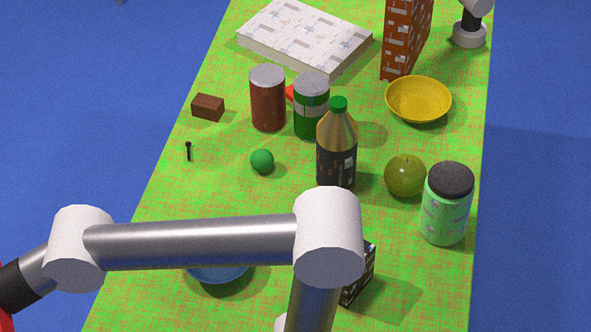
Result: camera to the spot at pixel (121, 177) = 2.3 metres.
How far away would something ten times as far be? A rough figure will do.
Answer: That would be 23 metres.
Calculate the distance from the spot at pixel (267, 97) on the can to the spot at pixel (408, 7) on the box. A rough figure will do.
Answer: It comes to 0.3 metres.
